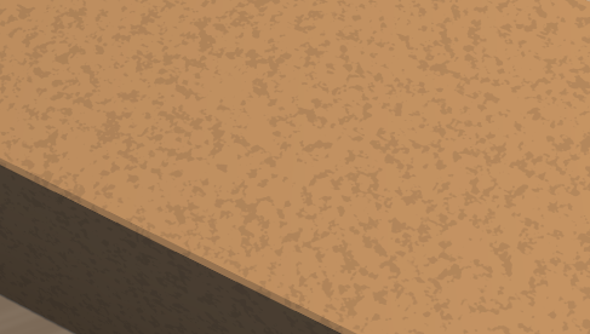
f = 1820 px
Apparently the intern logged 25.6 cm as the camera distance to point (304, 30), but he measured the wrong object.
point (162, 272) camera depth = 31.9 cm.
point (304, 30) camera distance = 34 cm.
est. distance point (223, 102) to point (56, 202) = 3.5 cm.
